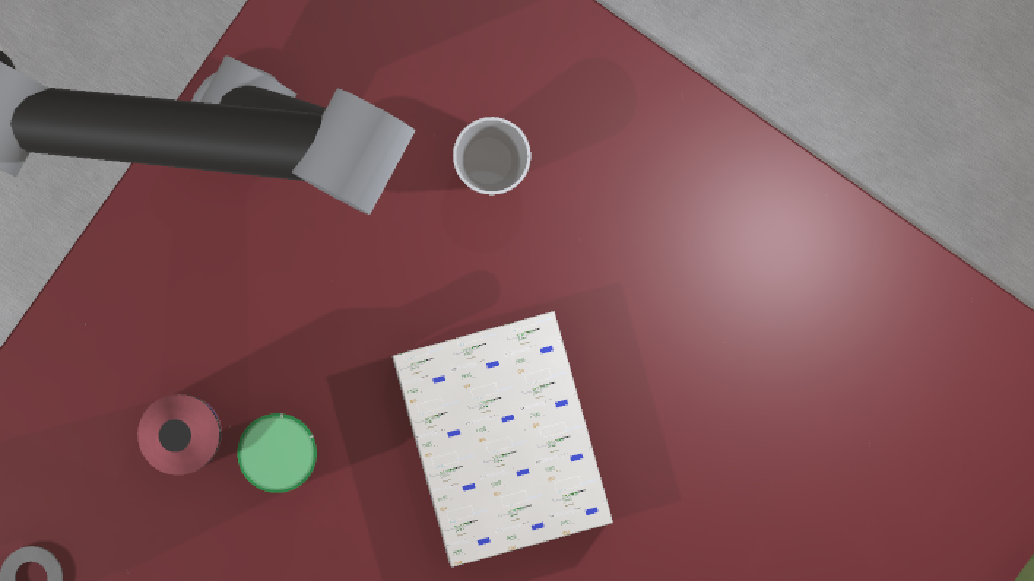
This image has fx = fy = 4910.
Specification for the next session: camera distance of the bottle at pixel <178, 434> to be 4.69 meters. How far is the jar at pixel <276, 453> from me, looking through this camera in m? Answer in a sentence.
The jar at pixel <276, 453> is at a depth of 4.67 meters.

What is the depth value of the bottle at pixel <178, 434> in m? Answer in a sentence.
The scene depth at the bottle at pixel <178, 434> is 4.5 meters.

